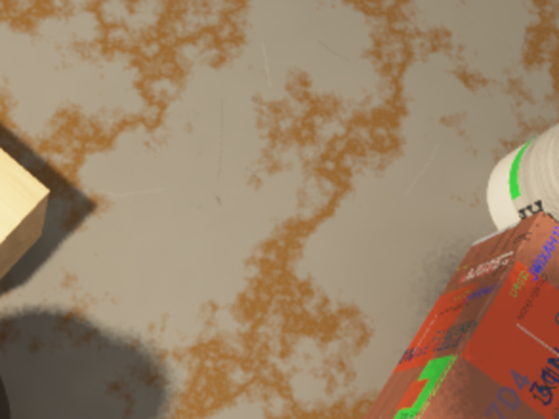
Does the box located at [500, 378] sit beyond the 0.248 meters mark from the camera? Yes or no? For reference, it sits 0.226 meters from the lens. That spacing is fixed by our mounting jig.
no
